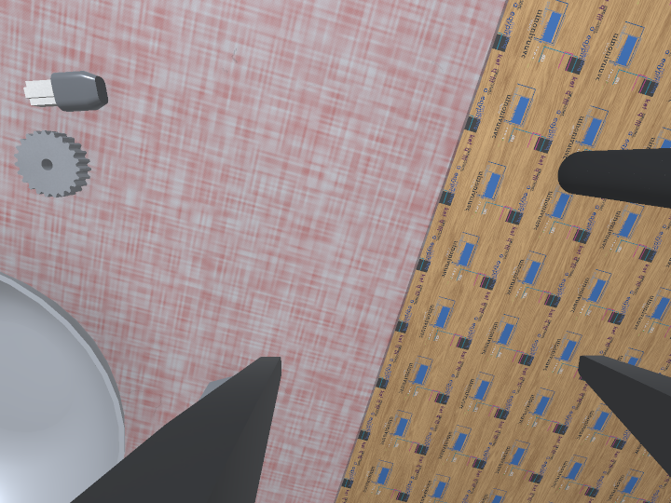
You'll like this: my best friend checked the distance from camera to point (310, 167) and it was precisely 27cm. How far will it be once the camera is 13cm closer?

14cm.

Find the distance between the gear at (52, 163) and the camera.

26cm.

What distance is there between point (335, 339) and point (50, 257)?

23cm.

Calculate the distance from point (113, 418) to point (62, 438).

8cm.

